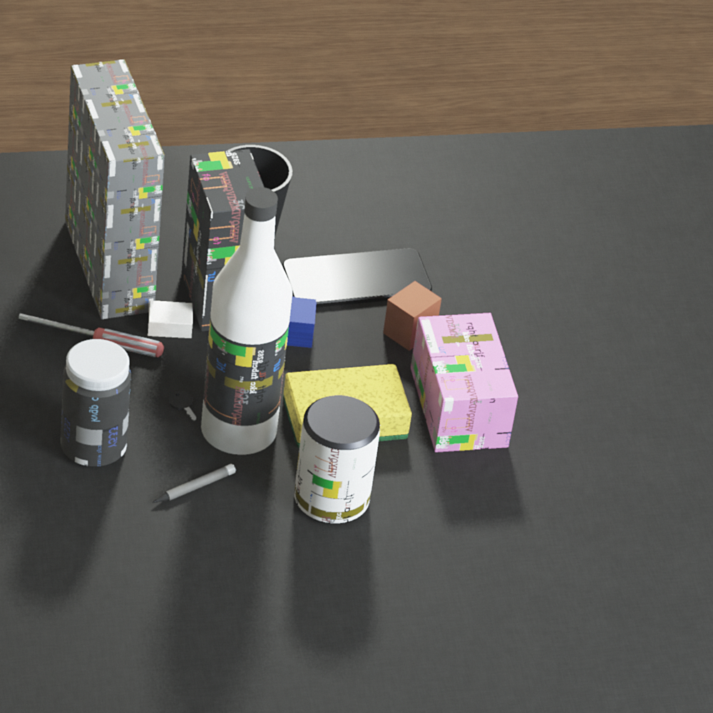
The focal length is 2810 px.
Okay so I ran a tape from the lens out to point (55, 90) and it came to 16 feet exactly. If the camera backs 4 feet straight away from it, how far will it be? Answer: 20 feet
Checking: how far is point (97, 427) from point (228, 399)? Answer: 0.5 feet
